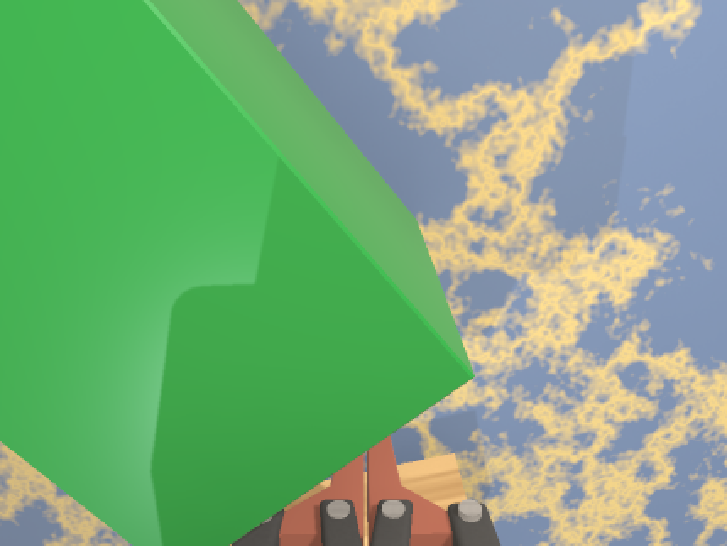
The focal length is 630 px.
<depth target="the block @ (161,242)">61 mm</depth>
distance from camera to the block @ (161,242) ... 61 mm
